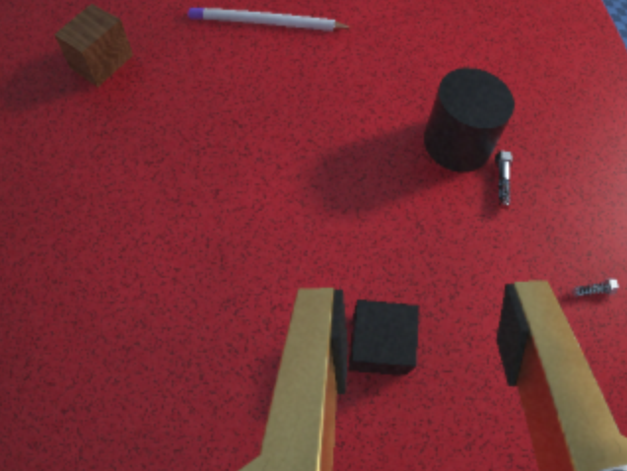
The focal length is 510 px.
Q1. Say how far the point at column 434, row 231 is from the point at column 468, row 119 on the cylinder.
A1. 2.3 inches

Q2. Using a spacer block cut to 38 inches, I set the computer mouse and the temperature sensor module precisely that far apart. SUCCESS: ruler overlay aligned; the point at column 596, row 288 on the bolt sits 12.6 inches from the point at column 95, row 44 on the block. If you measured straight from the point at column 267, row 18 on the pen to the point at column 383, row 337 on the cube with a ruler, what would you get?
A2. 8.8 inches

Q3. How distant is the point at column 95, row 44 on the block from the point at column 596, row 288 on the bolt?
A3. 12.6 inches

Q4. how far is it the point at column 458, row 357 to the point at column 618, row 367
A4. 3.5 inches

